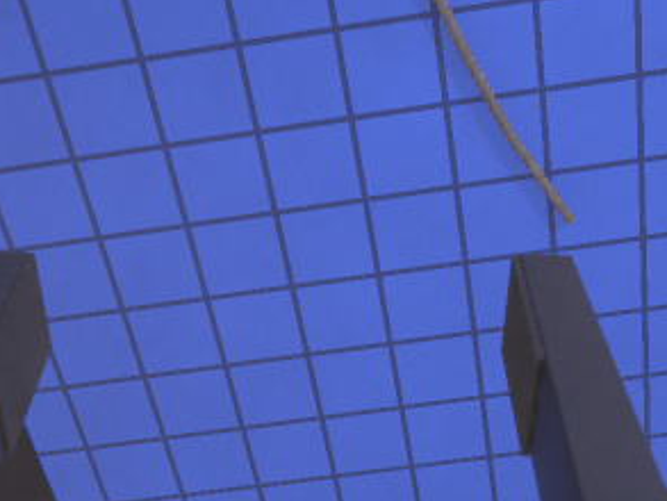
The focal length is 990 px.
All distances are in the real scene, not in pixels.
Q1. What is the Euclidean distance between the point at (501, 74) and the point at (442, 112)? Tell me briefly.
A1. Straight line: 29mm.

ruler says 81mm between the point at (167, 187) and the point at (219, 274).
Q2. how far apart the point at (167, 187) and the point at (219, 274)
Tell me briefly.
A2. Based on your figure, 81mm.

